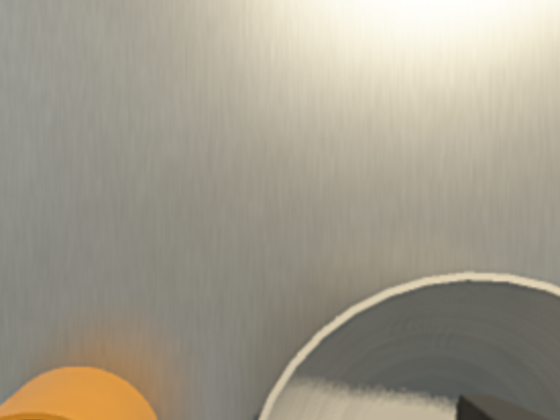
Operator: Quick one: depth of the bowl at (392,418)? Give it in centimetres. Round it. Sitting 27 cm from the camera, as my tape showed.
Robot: 27 cm
